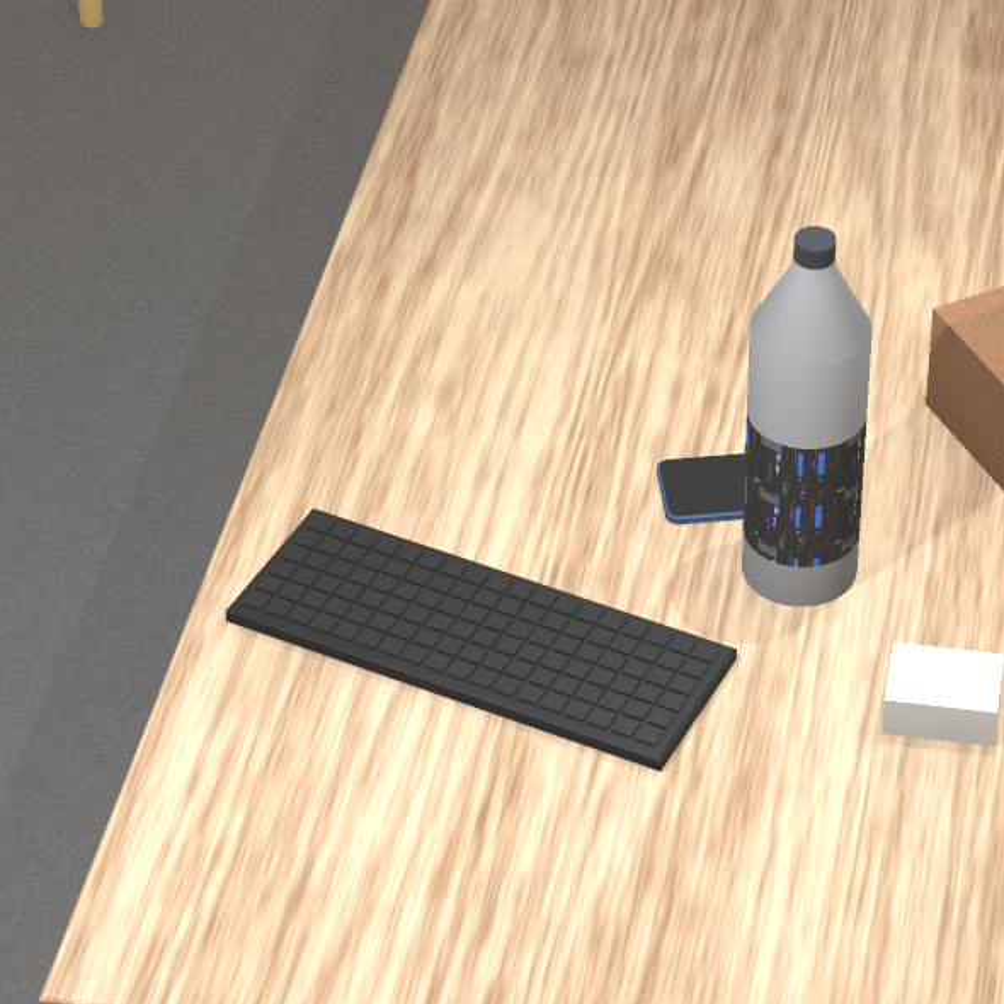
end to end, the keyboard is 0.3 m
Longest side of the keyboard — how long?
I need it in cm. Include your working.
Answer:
Real span = 30.0 cm, as given
Answer: 30.0 cm
